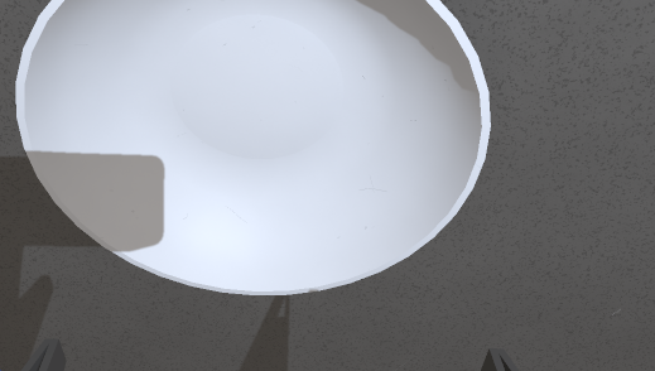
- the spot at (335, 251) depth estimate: 0.3 m
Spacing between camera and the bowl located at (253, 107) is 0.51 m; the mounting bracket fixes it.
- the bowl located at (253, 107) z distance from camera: 0.51 m
